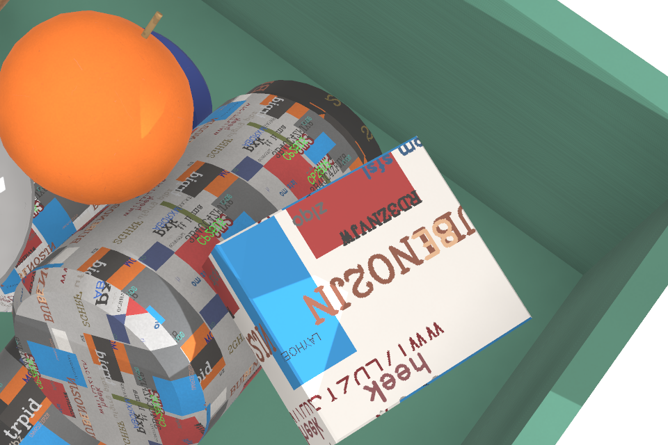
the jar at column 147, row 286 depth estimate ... 419mm.
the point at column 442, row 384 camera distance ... 593mm.
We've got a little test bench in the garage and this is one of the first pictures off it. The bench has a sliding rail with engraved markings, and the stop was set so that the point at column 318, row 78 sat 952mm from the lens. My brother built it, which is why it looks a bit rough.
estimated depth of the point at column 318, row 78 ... 952mm.
